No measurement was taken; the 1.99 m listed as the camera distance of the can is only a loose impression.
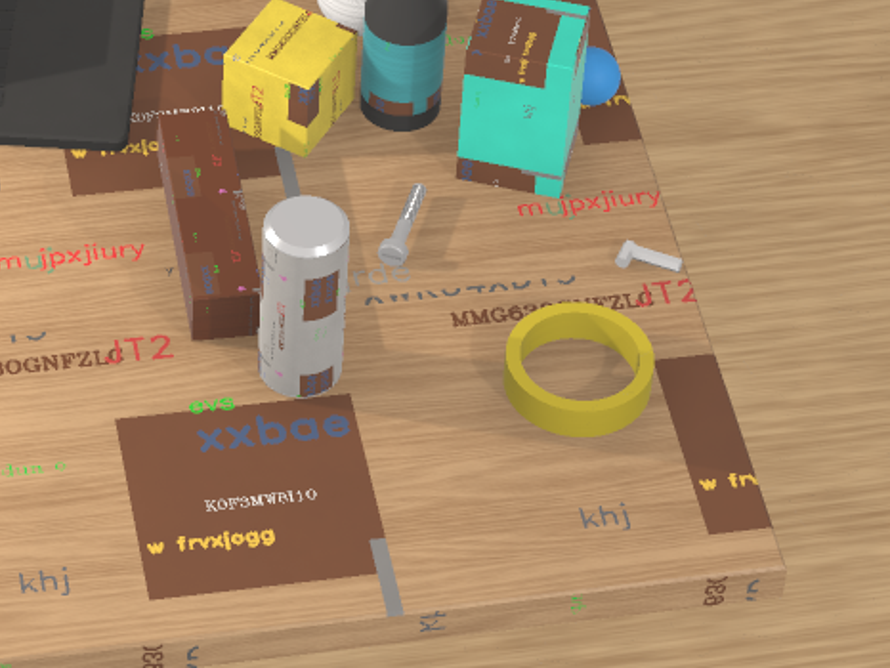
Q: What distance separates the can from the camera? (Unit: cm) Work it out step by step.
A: Physical size: about 5.2 cm
Opposite edges: (260, 295), (344, 298)
Size in the image = sqrt((344 - 260)^2 + (298 - 295)^2) = 84 px
Focal length: about 4210 px
Distance from the camera = focal length * physical size / size in the image = 4210 * 5.2 / 84 = 260.6 cm
